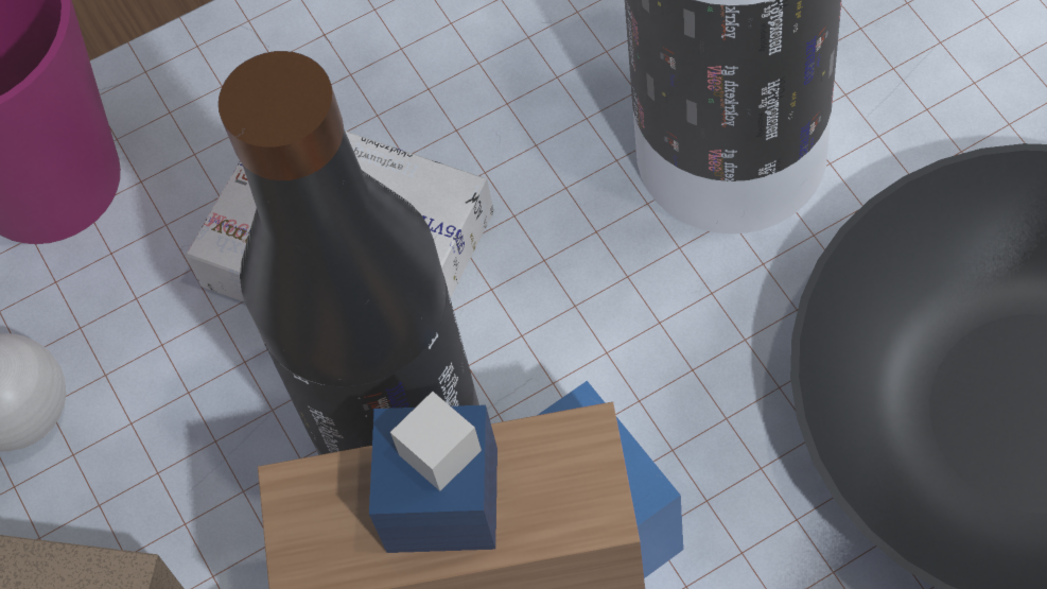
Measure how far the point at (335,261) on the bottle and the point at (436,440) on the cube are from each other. 5.9 centimeters.
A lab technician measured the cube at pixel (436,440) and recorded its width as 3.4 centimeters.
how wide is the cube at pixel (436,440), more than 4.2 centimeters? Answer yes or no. No.
